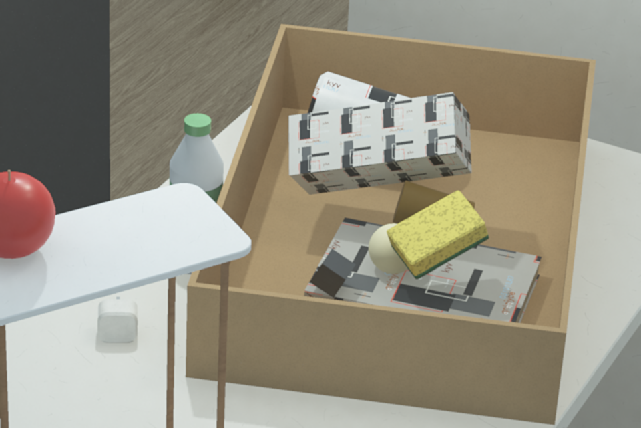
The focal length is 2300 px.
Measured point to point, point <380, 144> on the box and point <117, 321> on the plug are 0.4m apart.
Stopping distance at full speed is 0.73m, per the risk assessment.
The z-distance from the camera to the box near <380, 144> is 2.6m.
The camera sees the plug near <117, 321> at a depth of 2.5m.
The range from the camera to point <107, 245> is 2.1m.
